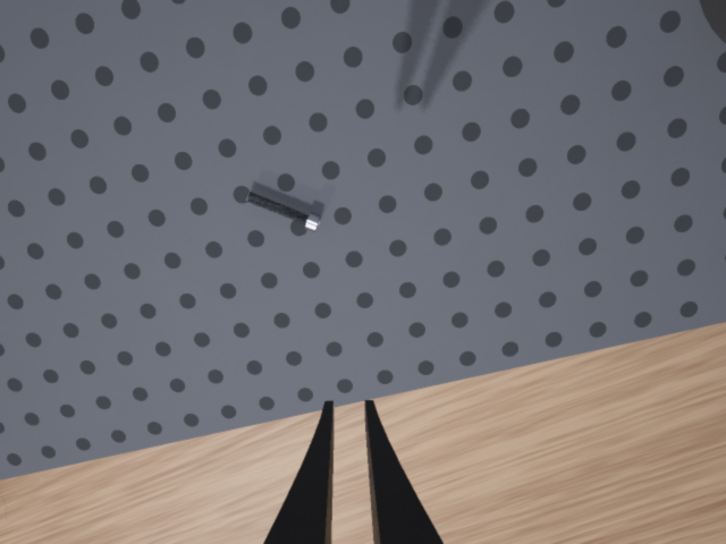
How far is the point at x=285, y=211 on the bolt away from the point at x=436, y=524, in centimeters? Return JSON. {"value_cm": 22}
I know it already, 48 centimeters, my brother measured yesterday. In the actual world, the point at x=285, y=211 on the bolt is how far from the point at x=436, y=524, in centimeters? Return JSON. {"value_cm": 48}
